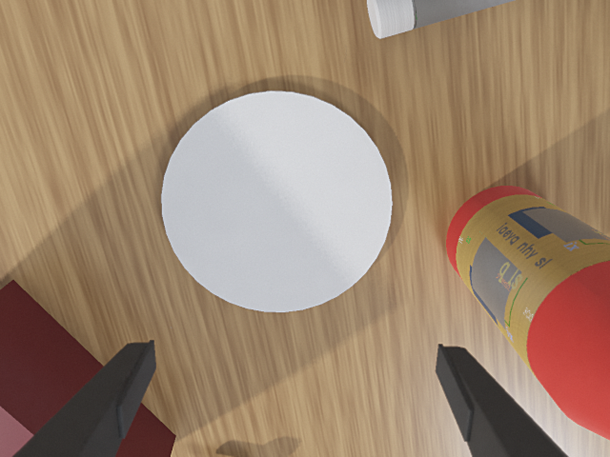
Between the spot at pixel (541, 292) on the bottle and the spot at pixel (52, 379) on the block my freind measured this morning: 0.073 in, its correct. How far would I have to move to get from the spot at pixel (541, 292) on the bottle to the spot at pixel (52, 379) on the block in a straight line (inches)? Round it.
About 7 in, going by the photo. Is 0.073 in a typo?
